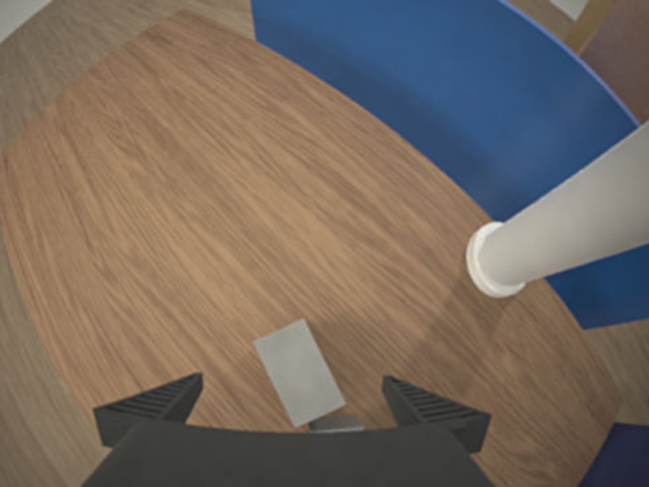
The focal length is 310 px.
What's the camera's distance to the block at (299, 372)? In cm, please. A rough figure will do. 24 cm.
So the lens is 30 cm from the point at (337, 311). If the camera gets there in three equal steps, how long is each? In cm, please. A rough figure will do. 10 cm.
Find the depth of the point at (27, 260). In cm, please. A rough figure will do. 28 cm.
